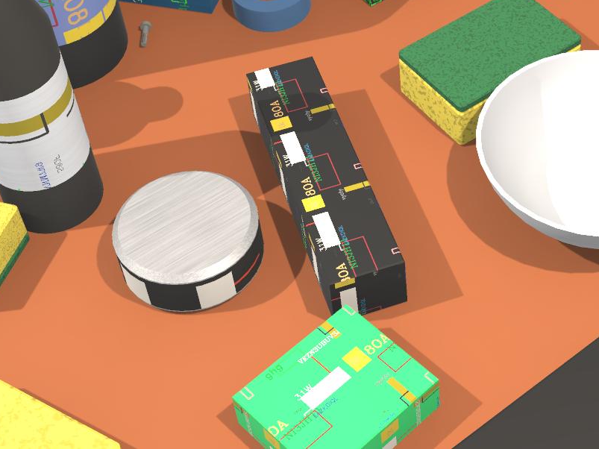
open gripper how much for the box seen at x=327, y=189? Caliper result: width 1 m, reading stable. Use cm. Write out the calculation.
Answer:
1 m can't be right, so I'll go by the picture.
Distance from the camera: about 77.4 cm
Edge pixels: (287, 202), (364, 173)
Span in pixels = sqrt((364 - 287)^2 + (202 - 173)^2) = 82 px
Focal length: about 1300 px
Physical span = distance from the camera * span in pixels / focal length = 77.4 * 82 / 1300 = 4.9 cm
